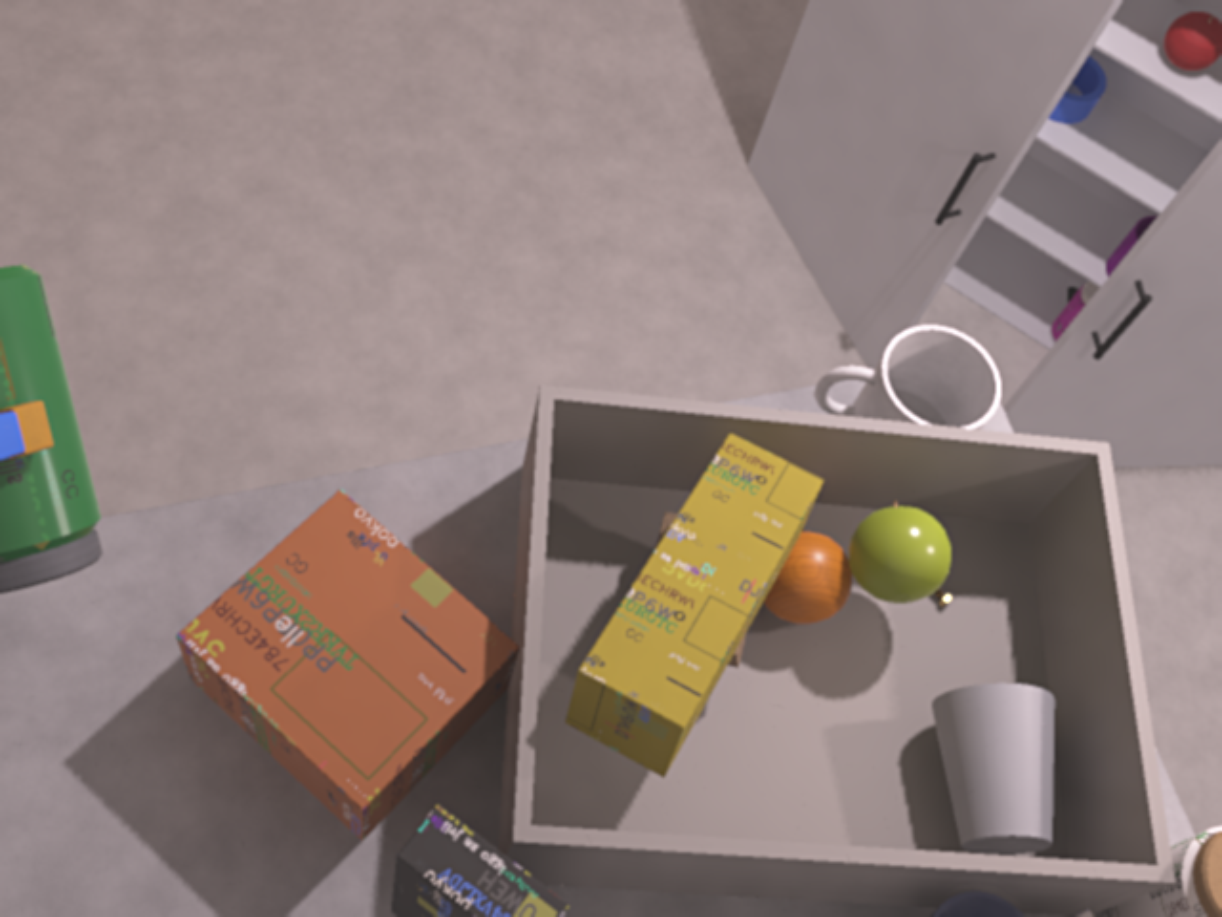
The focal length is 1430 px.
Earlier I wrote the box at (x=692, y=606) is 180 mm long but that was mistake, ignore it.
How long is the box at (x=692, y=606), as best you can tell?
217 mm
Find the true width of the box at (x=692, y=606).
71 mm
